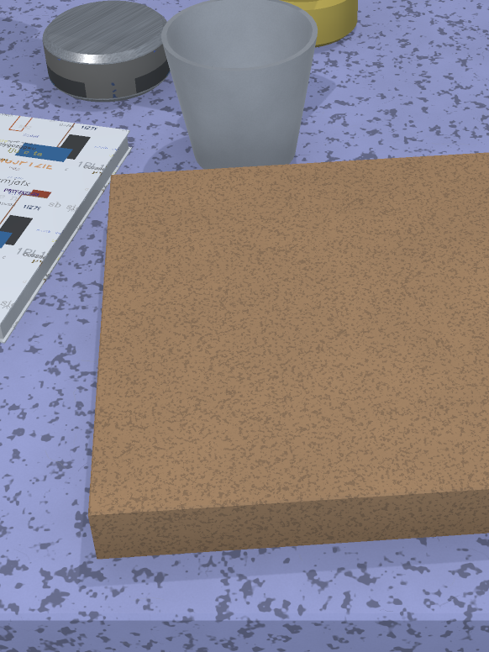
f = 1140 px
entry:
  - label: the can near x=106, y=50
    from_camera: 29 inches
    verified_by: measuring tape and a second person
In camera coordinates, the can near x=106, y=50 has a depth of 29 inches.
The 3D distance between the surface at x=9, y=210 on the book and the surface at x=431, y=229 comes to 9.3 inches.
